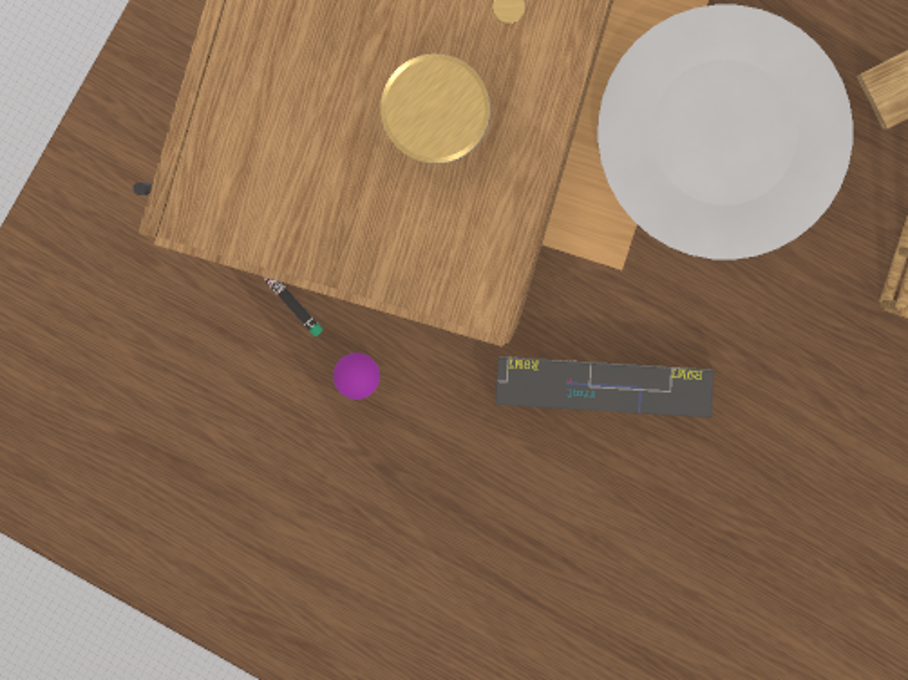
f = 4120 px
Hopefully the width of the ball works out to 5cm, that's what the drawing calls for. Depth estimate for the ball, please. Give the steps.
True span ≈ 4.1 cm
Edges: (333, 376), (378, 376)
Apparent span = 378 − 333 = 45 px
Distance = focal length × true span / apparent span = 4120 × 4.1 / 45 = 375.4 cm
